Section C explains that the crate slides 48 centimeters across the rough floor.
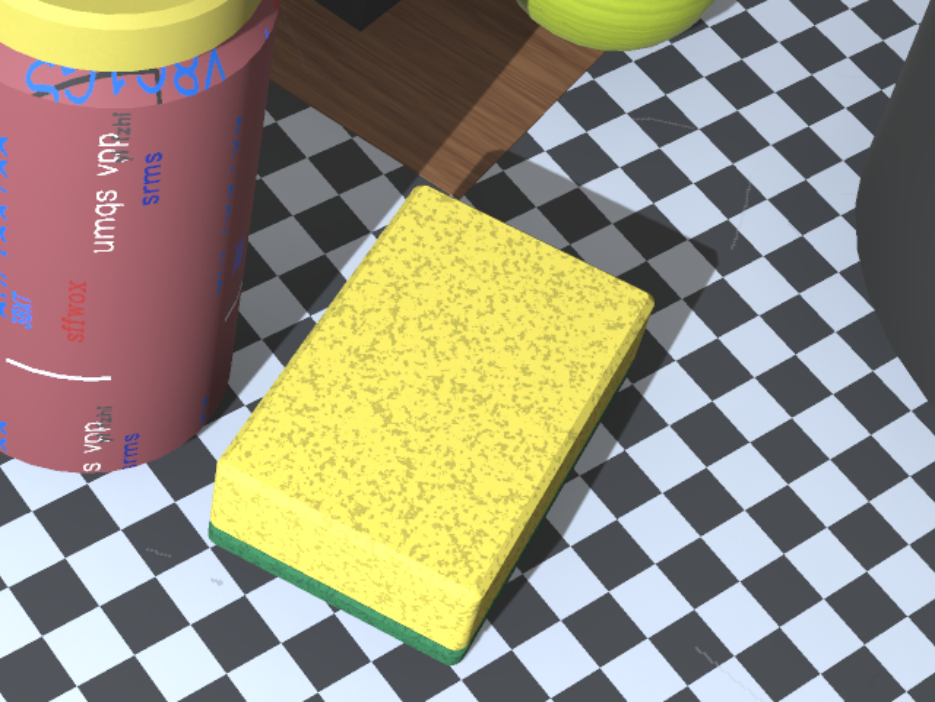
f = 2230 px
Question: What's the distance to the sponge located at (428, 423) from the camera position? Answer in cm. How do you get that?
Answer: Actual size ≈ 10.5 cm
Opposite edges: (318, 597), (528, 236)
Size in pixels = √((528 - 318)² + (597 - 236)²) = 418 px
Distance from the camera = focal length × actual size / size in pixels = 2230 × 10.5 / 418 = 56.0 cm
